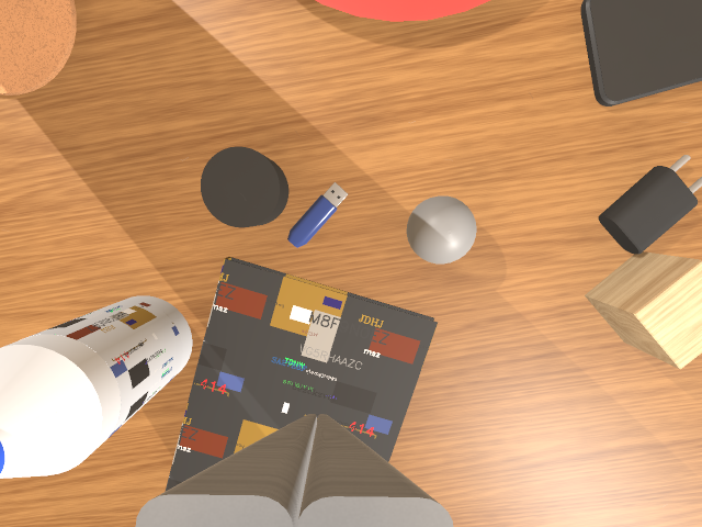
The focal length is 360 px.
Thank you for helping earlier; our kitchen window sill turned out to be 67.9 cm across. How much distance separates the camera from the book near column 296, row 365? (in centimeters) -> 25.4 cm
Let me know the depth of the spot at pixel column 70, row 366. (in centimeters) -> 16.4 cm
